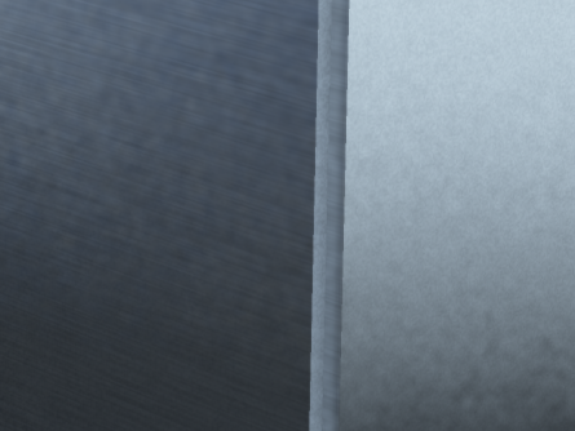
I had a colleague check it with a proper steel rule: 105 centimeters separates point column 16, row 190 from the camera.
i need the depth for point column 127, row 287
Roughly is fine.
101 centimeters.

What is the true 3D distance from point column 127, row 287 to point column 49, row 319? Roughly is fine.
4 centimeters.

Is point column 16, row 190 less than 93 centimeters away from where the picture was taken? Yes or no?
No.

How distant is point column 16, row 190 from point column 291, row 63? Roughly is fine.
14 centimeters.

